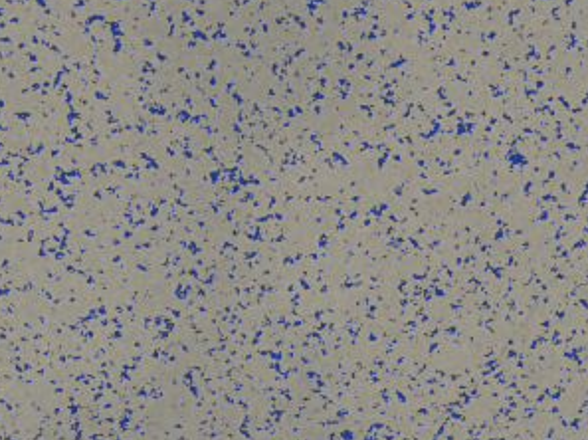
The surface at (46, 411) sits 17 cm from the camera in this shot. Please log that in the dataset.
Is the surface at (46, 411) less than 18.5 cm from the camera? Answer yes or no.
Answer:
Yes
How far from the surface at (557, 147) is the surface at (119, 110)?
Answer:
About 6.9 cm
